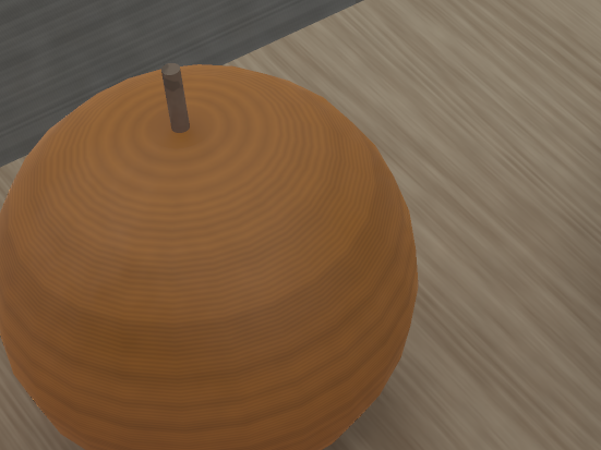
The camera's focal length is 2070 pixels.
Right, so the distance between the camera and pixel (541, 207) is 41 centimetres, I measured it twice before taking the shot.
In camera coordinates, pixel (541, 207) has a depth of 41 centimetres.
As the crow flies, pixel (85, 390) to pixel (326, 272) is 4 centimetres.
